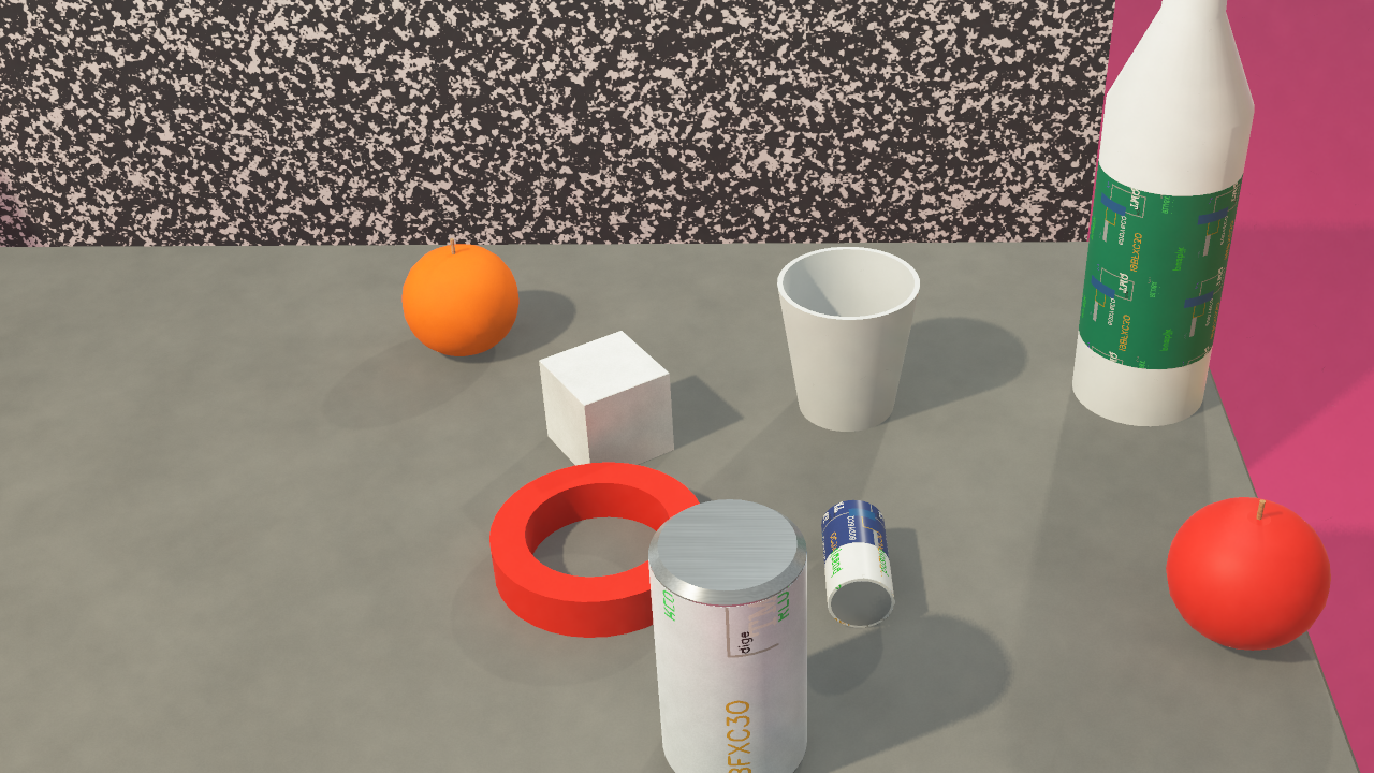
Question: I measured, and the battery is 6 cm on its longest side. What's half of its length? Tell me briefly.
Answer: It works out to 3 cm.

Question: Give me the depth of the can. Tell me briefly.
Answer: 55.9 cm.

